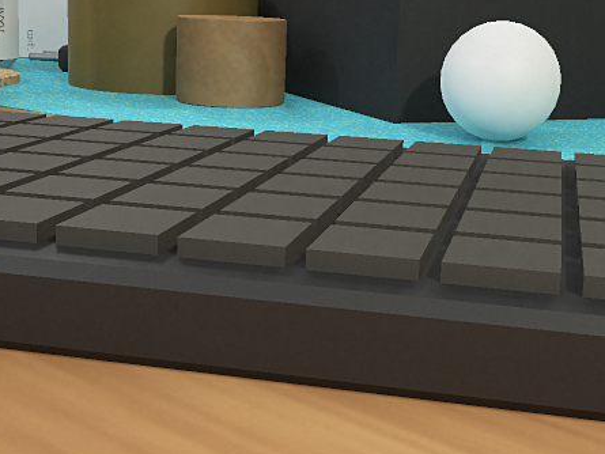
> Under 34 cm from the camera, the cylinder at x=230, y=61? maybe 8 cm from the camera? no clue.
No
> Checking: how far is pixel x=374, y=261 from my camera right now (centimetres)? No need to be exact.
Roughly 14 cm
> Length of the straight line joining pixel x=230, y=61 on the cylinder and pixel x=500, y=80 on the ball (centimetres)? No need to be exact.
Roughly 13 cm
